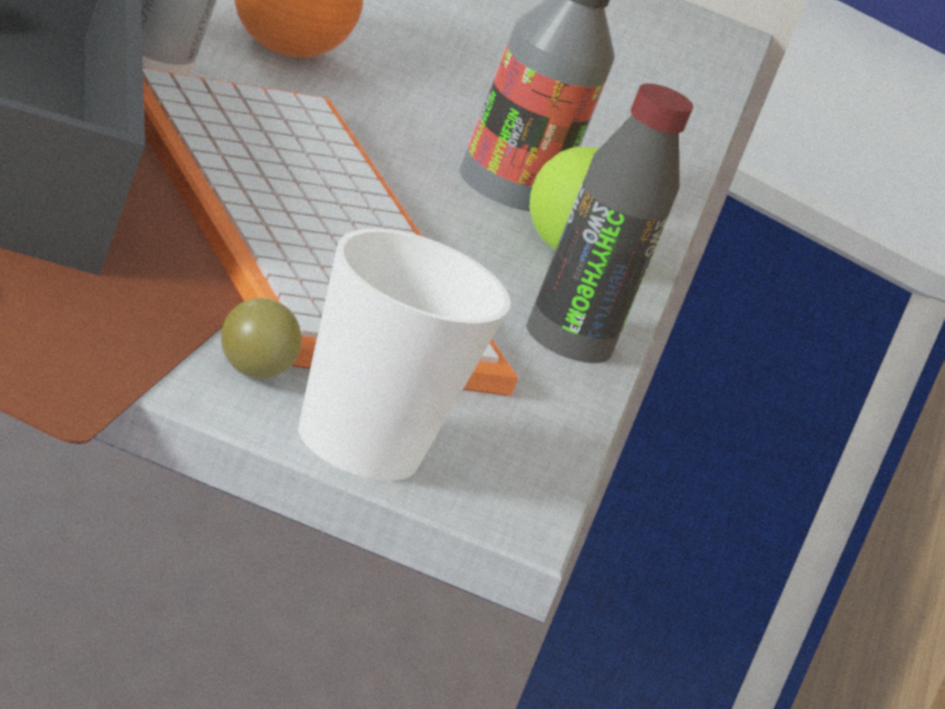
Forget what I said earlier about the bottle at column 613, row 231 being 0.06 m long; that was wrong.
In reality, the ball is 0.04 m wide.
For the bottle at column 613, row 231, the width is 0.05 m.
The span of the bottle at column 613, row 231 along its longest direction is 0.15 m.
